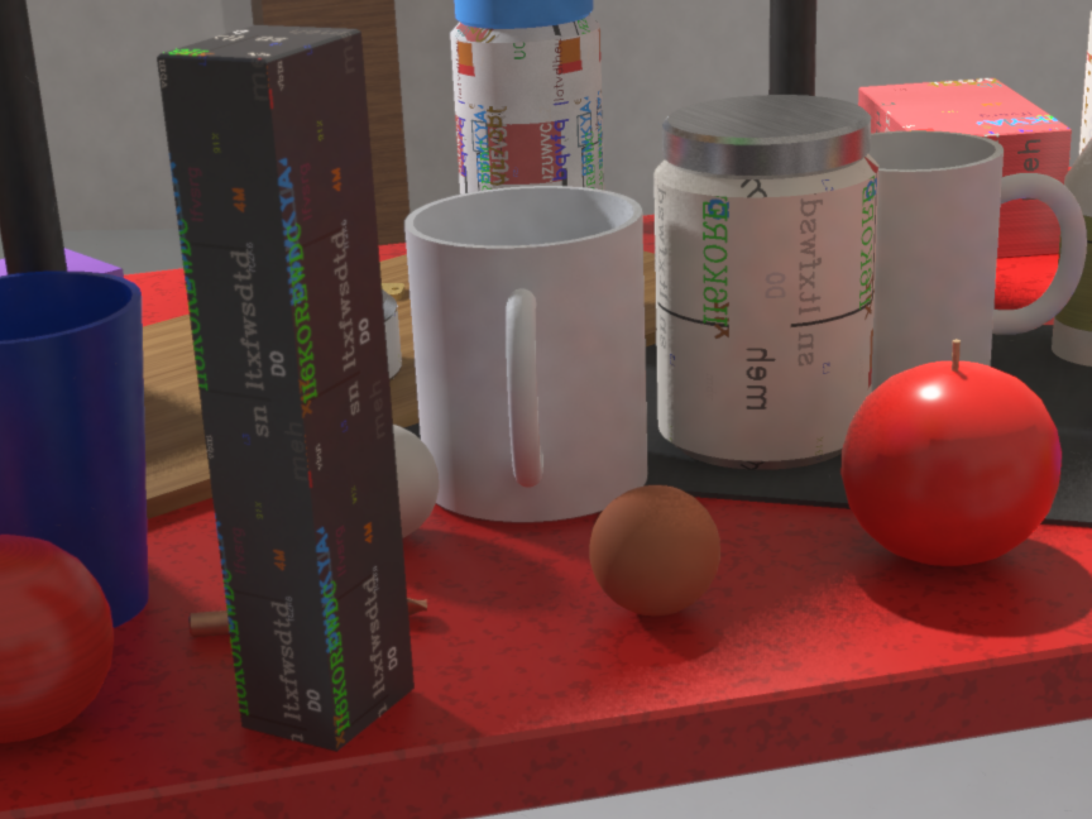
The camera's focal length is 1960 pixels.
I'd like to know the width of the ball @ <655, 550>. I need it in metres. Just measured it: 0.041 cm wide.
0.041 cm can't be right. It looks like about 0.041 m.
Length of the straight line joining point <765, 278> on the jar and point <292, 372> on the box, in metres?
Looks like 0.247 m.
